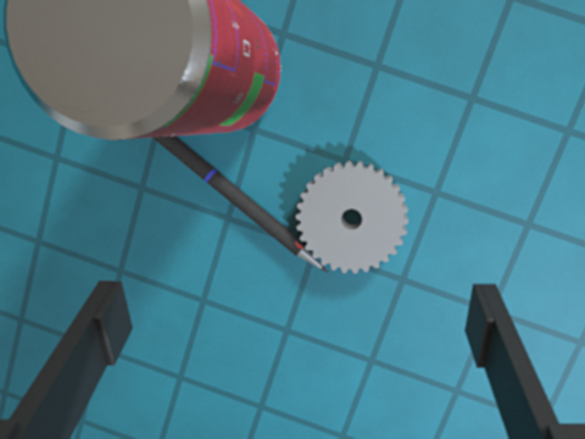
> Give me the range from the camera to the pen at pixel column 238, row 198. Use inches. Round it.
It's 11 inches away.
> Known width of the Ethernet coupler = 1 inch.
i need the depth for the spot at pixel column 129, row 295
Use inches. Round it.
It's roughly 12 inches from the lens.
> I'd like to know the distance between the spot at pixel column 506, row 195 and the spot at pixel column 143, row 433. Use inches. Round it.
Somewhere around 10 inches.
